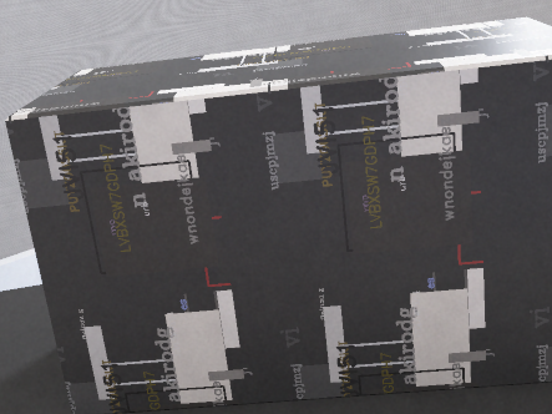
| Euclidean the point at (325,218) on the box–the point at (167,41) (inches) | 118.9 |
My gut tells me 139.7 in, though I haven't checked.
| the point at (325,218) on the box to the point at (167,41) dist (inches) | 118.9 |
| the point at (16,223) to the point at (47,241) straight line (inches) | 118.9 |
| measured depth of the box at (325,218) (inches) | 6.7 |
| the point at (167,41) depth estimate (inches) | 121.5 |
